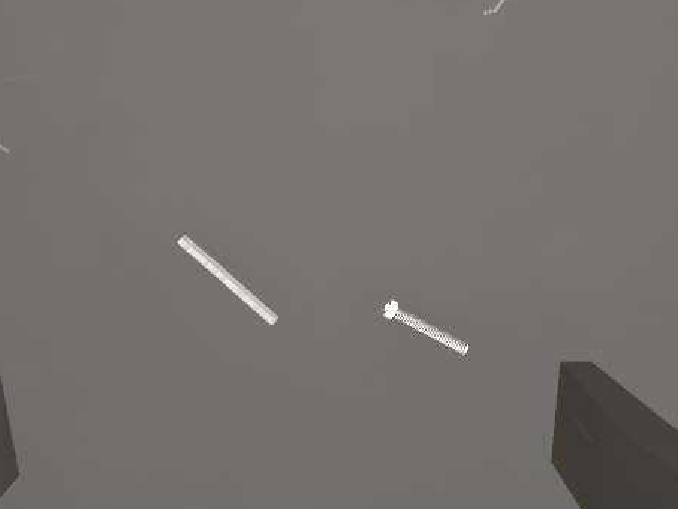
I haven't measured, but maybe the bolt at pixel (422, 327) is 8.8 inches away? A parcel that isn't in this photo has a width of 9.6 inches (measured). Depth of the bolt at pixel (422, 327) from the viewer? I'd say 5 inches.
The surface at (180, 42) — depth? About 4.3 inches from the camera.
